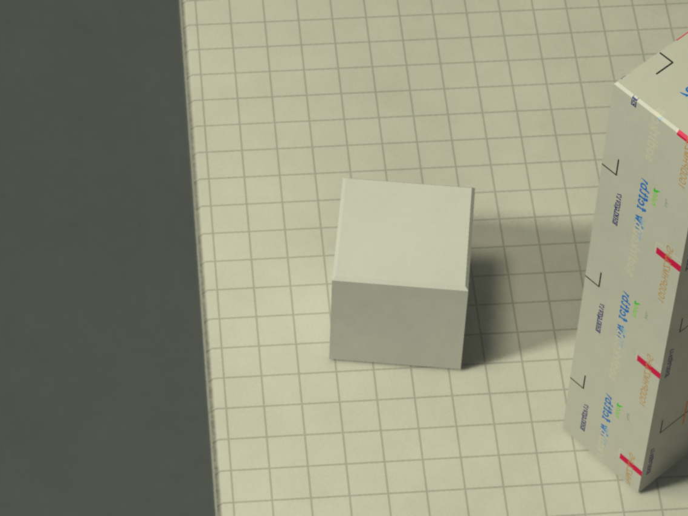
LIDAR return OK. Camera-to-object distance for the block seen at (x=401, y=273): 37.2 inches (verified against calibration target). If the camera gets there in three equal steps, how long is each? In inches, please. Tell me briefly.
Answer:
That comes to 12.4 inches.
